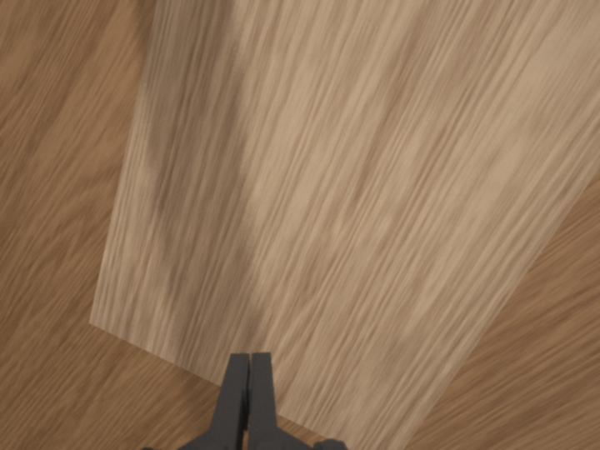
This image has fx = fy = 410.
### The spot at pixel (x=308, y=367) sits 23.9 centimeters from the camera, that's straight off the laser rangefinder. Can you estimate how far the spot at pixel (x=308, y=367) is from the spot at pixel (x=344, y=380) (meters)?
0.022 metres

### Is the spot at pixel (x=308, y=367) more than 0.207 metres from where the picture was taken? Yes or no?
yes

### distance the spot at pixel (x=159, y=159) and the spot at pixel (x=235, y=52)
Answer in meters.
0.068 metres

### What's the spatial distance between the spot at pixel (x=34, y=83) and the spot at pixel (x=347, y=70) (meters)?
0.166 metres

